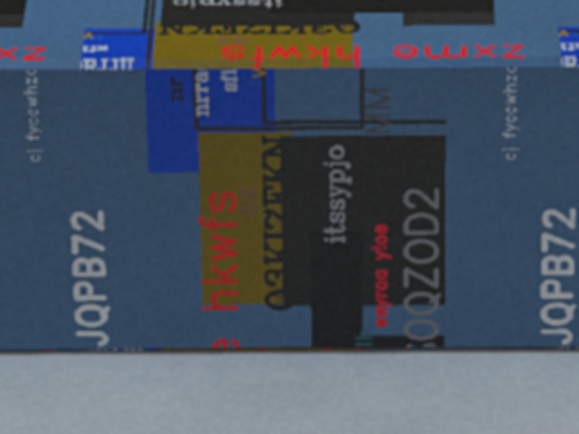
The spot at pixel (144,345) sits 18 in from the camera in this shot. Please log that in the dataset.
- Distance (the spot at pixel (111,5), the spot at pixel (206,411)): 1.8 in.
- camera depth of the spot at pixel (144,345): 18 in.
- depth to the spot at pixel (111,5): 17.8 in.
